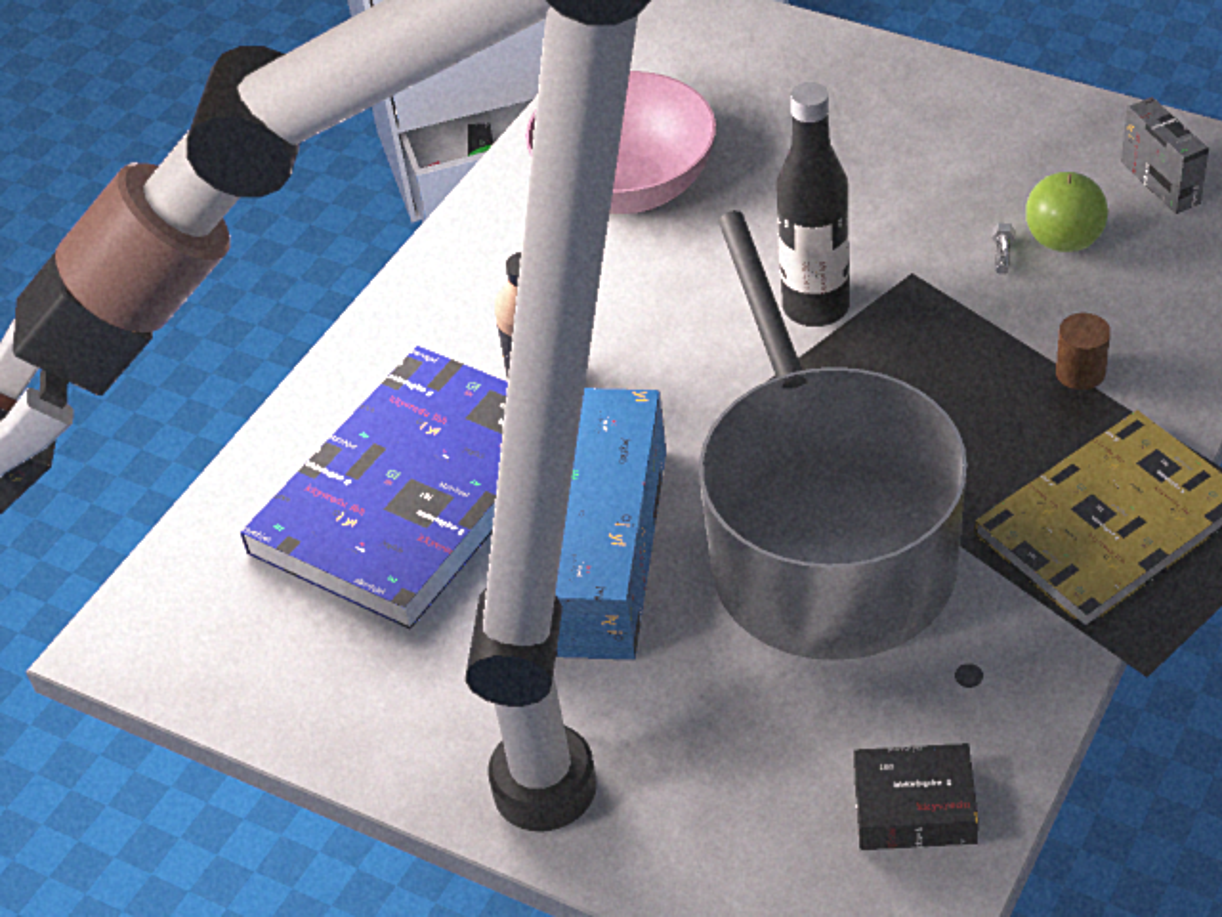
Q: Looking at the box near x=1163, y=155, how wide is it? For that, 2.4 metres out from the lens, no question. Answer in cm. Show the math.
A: Distance ≈ 240.0 cm, as given
Endpoints: (1126, 120), (1202, 190)
Apparent size = √((1202 − 1126)² + (190 − 120)²) = 103 px
Focal length ≈ 2100 px
True size = distance × apparent size / focal length = 240.0 × 103 / 2100 = 11.8 cm
